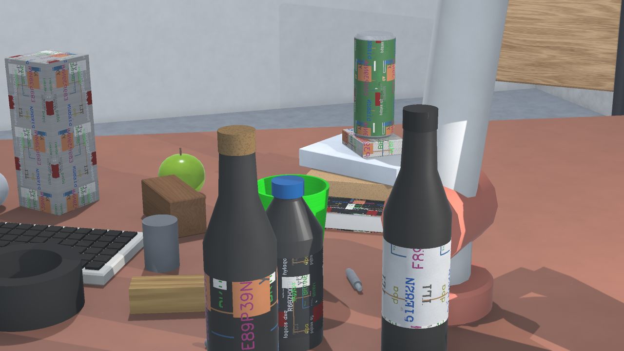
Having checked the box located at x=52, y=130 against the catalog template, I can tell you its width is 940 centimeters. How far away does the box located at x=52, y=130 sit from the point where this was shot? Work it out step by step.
940 centimeters can't be right, so I'll go by the picture.
True span ≈ 10.3 cm
Edge pixels: (12, 136), (93, 128)
Span in the image = √((93 − 12)² + (136 − 128)²) = 81 px
Focal length ≈ 970 px
Depth = focal length × true span / span in the image = 970 × 10.3 / 81 = 123.3 cm
